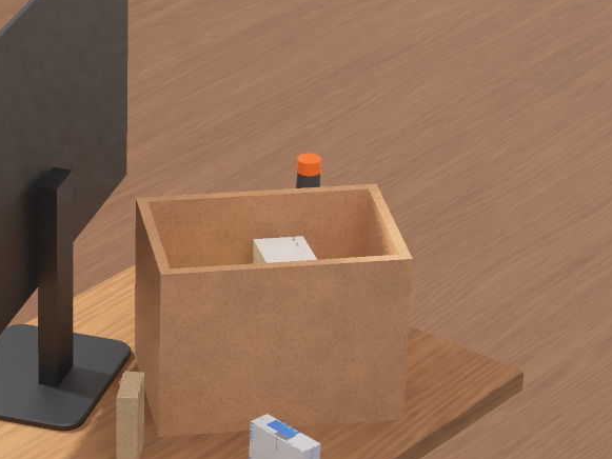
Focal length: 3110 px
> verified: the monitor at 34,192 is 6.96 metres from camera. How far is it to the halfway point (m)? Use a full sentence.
That comes to 3.48 metres.
